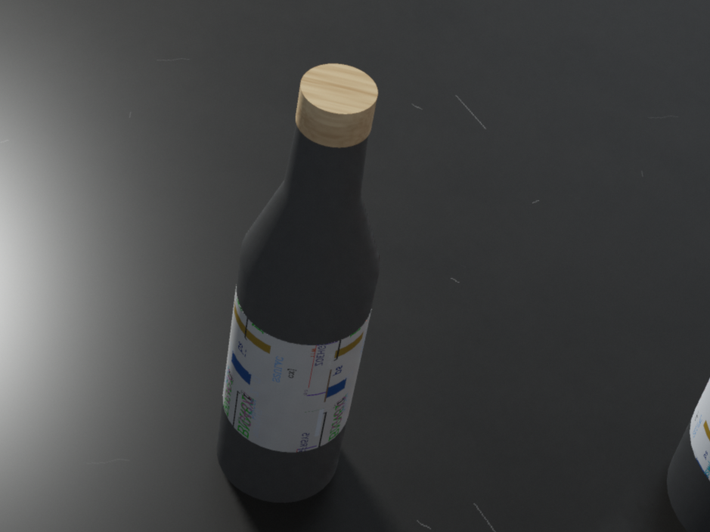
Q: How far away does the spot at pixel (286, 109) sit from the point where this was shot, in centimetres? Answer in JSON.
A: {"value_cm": 93.2}
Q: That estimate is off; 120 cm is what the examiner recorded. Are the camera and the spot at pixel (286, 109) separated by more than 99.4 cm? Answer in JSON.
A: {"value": true}
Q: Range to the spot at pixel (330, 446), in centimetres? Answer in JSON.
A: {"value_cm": 92}
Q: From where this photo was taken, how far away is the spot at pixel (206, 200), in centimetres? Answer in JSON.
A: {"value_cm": 111.7}
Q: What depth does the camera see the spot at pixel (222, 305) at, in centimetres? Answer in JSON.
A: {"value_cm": 104.7}
